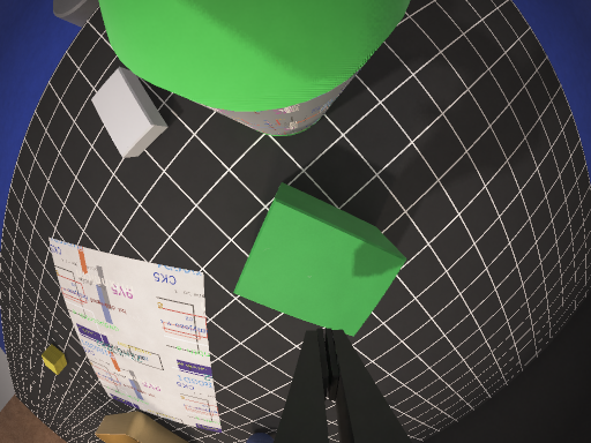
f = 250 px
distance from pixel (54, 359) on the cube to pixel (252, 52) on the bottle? 50 cm
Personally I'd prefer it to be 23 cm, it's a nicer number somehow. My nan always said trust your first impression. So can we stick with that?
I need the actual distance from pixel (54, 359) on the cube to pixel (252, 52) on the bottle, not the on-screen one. 50 cm
